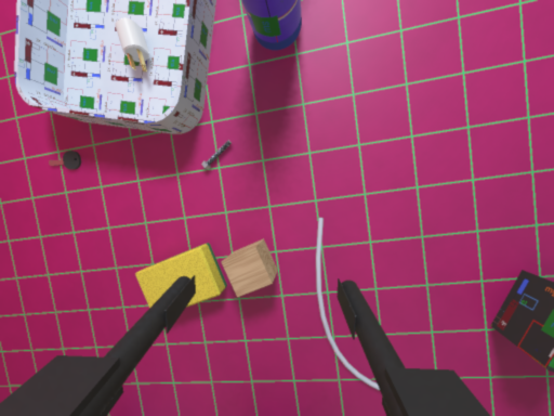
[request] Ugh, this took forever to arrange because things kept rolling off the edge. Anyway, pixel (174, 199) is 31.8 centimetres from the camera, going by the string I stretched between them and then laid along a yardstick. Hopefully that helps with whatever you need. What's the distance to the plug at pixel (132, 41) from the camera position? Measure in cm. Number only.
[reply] 27.5
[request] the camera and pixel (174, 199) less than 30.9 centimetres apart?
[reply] no
